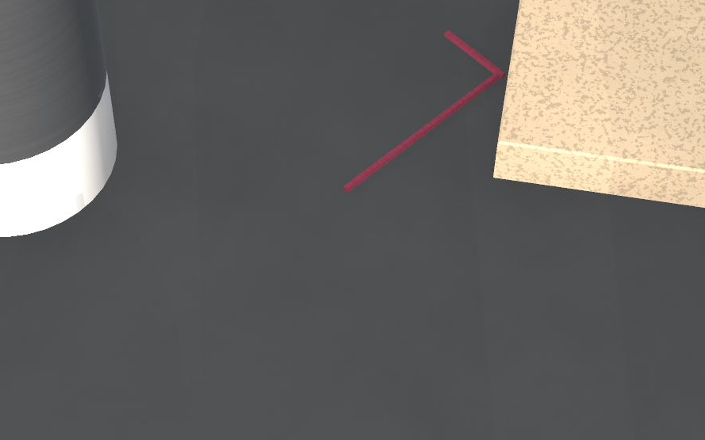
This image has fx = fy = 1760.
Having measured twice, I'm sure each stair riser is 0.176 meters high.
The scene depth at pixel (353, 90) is 0.653 meters.
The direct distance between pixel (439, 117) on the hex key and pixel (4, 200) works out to 0.159 meters.
